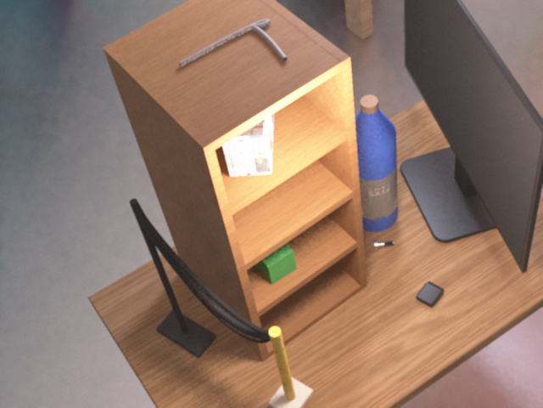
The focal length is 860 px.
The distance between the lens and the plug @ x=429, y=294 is 1.54 metres.
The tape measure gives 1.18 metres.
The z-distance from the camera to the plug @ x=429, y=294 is 1.18 metres.
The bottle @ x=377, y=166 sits 1.15 metres from the camera.
